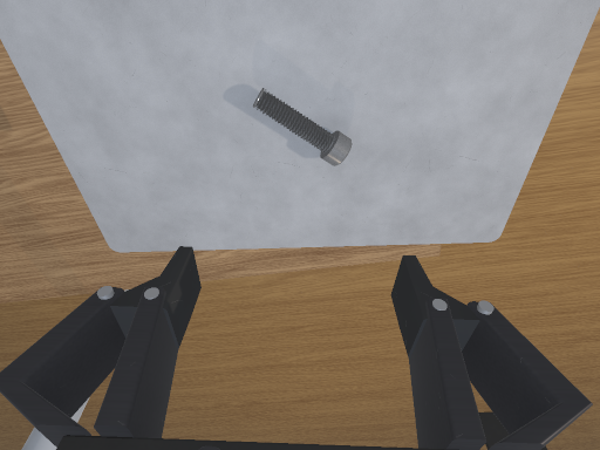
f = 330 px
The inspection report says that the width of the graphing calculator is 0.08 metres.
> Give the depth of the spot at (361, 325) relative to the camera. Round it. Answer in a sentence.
Its depth is about 1.74 metres.
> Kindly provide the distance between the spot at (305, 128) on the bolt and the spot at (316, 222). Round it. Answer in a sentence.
That's roughly 0.13 metres.
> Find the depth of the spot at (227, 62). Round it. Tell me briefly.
Somewhere near 0.29 metres.
